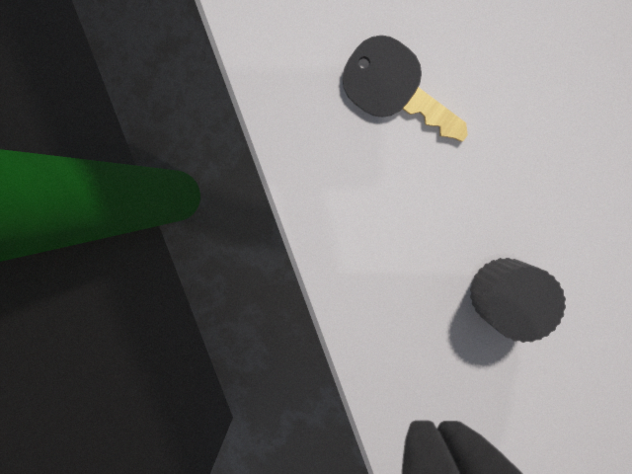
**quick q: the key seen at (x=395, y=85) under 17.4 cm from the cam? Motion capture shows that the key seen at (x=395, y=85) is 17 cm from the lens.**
yes

